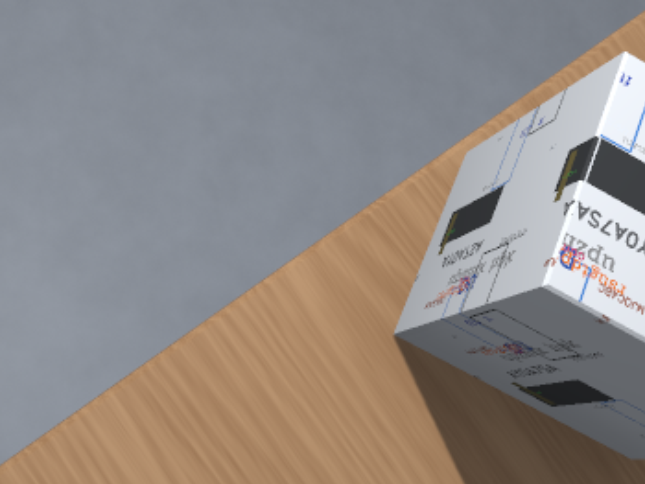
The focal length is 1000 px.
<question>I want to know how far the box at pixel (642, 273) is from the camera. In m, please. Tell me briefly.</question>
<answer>Along the camera's viewing axis, the box at pixel (642, 273) is 0.229 m out.</answer>
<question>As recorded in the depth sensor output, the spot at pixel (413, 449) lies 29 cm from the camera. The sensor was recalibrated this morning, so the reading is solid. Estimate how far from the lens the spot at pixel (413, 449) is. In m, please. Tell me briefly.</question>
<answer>The spot at pixel (413, 449) has a depth from the camera of 0.29 m.</answer>
